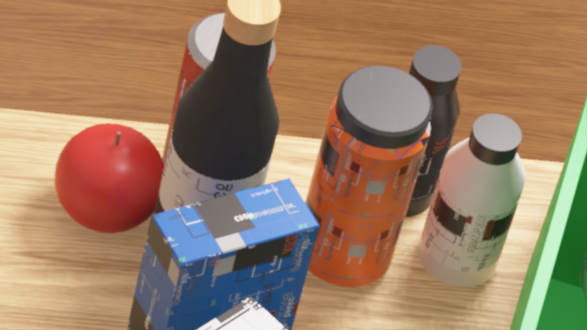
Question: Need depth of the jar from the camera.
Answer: The z-distance from the camera to the jar is 2.02 meters.

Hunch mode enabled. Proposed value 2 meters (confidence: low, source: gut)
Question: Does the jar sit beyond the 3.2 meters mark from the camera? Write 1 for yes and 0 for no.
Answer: 0

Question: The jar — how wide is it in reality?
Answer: Measured across, the jar comes to 0.06 meters.

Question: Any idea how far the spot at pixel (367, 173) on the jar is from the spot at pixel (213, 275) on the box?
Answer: The segment joining the spot at pixel (367, 173) on the jar and the spot at pixel (213, 275) on the box has a length of 0.15 meters.

